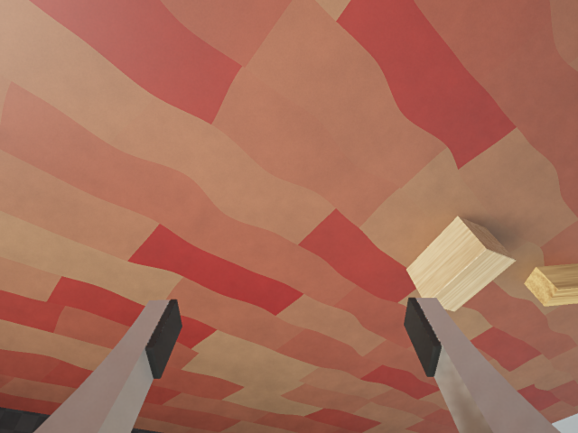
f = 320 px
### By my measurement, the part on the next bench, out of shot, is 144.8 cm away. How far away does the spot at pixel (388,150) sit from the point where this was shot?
around 26.3 cm

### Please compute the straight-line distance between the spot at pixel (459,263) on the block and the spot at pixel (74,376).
around 47.4 cm

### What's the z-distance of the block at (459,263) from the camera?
around 29.9 cm

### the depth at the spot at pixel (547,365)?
around 56.5 cm

